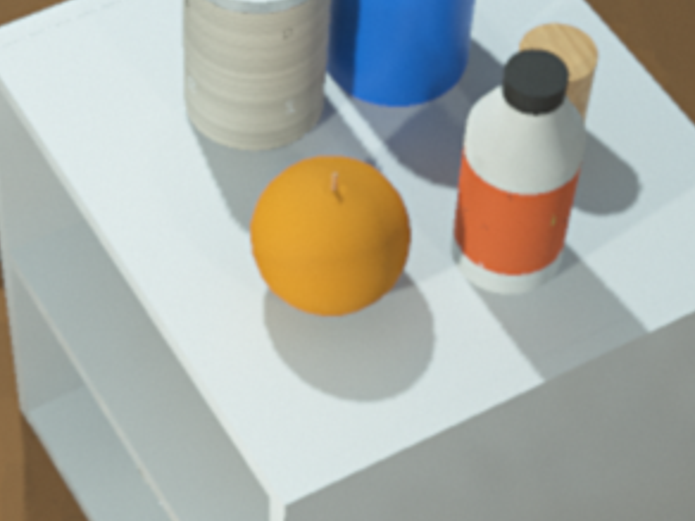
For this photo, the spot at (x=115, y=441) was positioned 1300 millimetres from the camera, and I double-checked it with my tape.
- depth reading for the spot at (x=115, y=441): 1300 millimetres
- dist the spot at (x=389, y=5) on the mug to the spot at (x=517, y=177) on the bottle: 120 millimetres
